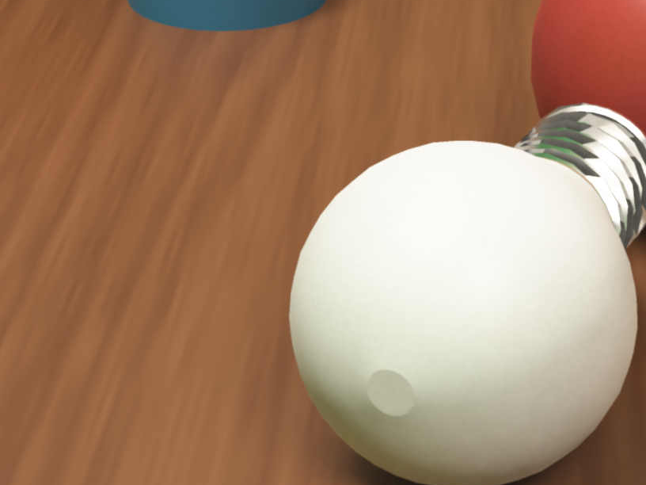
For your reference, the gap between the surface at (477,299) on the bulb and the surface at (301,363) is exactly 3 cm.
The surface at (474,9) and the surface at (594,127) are 15 cm apart.
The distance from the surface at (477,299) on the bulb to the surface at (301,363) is 3 cm.
